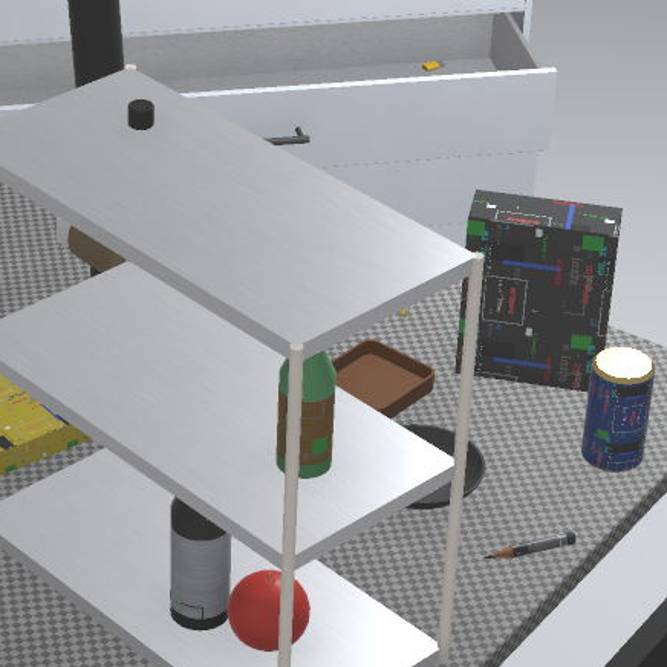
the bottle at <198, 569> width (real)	0.06 m
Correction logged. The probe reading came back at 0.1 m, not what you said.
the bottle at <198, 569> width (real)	0.1 m
